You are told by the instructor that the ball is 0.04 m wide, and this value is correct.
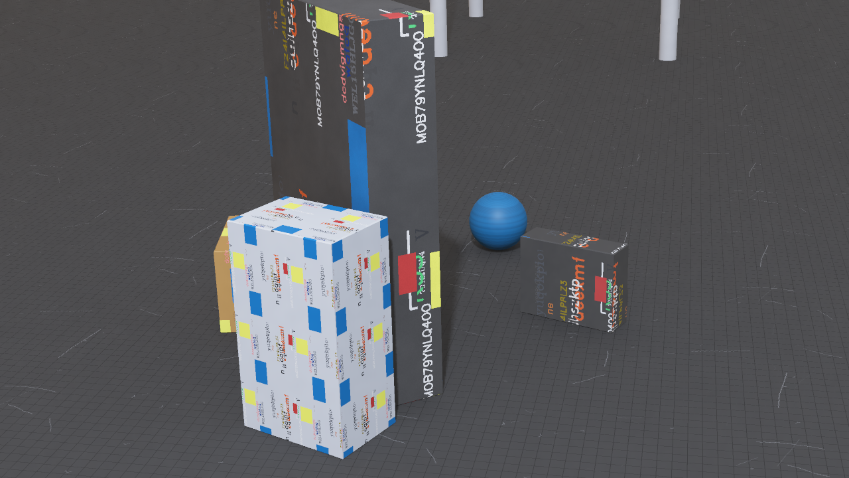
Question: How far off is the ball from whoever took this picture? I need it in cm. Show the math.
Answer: Actual size ≈ 4.0 cm, as given
Edge pixels: (469, 221), (526, 221)
Apparent size = 526 - 469 = 57 px
Focal length ≈ 1240 px
Distance = focal length × actual size / apparent size = 1240 × 4.0 / 57 = 87.0 cm
